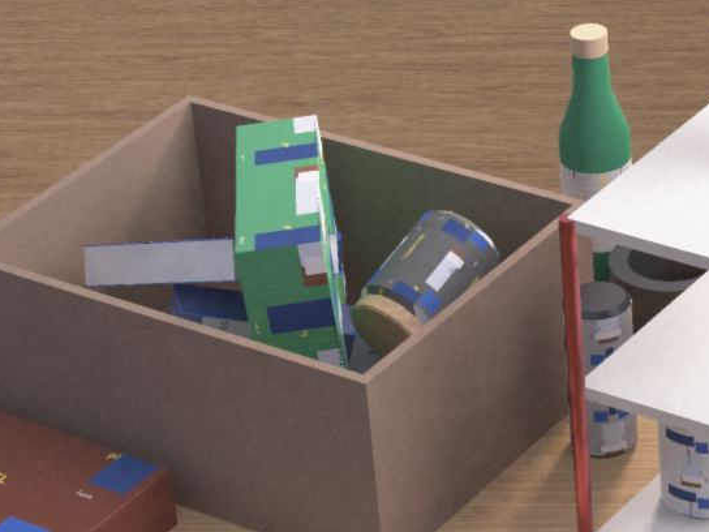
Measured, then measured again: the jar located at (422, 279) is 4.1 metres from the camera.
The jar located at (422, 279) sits 4.1 metres from the camera.
